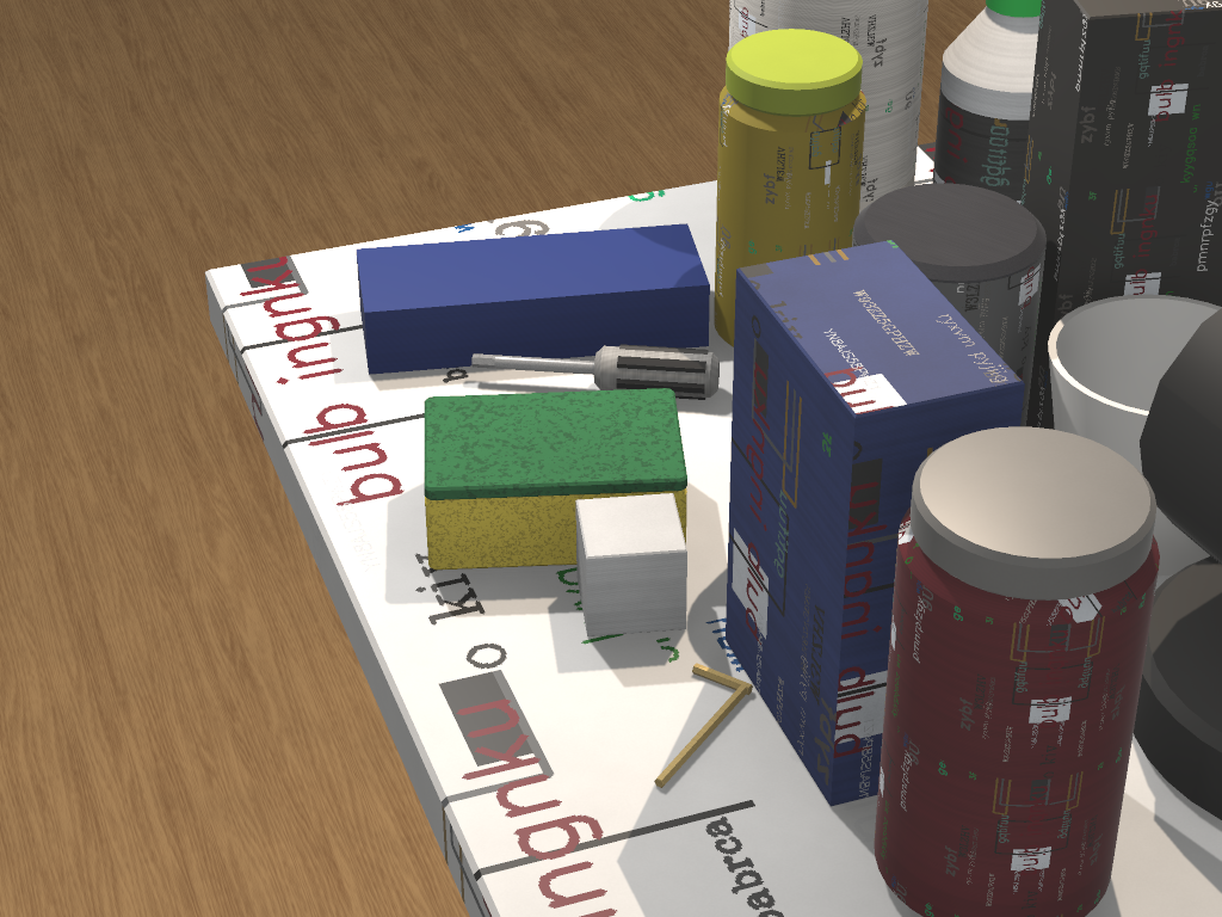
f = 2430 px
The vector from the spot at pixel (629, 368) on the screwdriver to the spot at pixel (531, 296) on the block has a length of 5.6 cm.
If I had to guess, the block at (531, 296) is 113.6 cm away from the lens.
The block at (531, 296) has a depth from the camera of 104.5 cm.
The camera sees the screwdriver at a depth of 102.5 cm.
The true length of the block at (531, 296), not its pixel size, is 15.1 cm.
